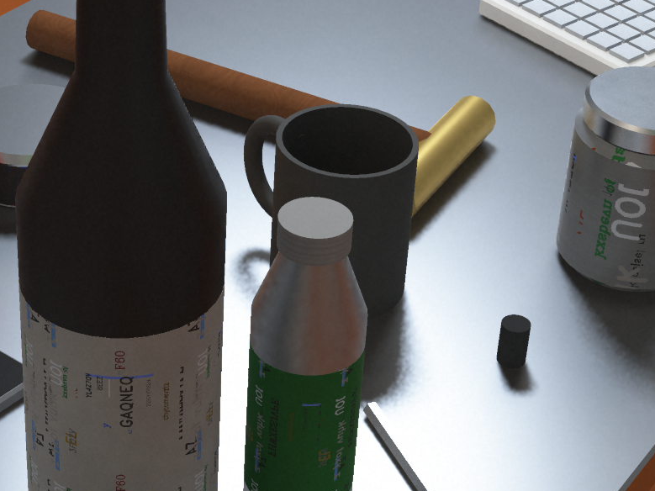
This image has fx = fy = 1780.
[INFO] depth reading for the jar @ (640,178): 89.3 cm.
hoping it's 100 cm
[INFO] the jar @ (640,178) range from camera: 89.3 cm.
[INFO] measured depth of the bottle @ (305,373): 72.1 cm.
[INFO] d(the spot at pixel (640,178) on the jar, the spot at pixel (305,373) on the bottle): 25.4 cm.
